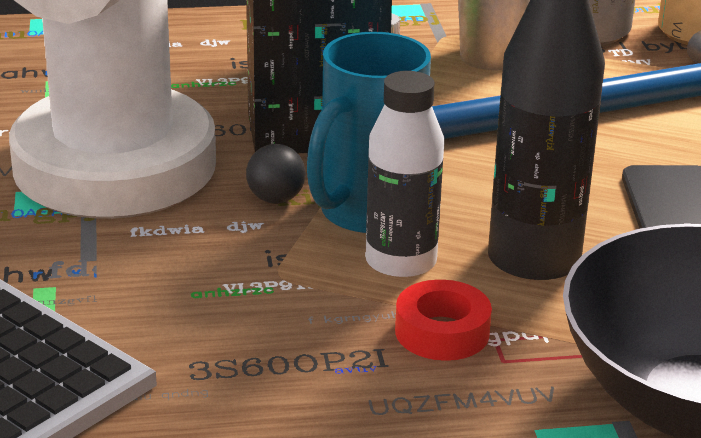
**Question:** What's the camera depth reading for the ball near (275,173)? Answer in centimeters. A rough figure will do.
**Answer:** 99 cm

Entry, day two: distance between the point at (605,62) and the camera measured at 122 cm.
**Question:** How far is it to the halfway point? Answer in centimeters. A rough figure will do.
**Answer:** 61 cm

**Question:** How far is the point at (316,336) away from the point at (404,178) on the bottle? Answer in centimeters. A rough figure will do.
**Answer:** 11 cm

